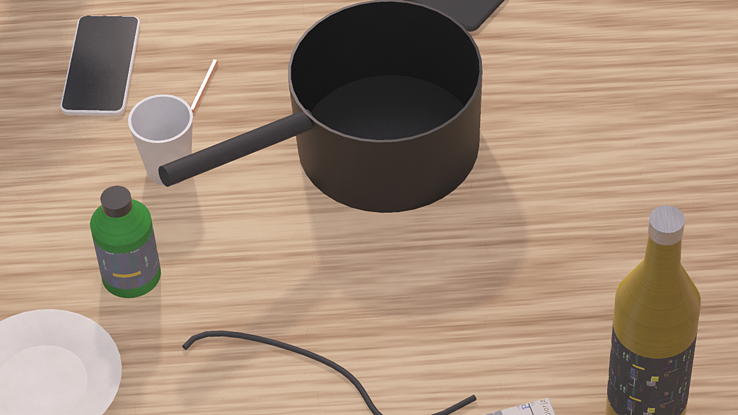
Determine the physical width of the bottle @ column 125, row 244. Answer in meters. around 0.06 metres
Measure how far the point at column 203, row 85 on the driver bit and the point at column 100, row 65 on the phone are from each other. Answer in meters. around 0.12 metres
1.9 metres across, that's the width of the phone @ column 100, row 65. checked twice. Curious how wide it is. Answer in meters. 1.9 metres can't be right. It looks like about 0.07 metres.
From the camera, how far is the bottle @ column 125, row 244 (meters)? around 2.09 metres
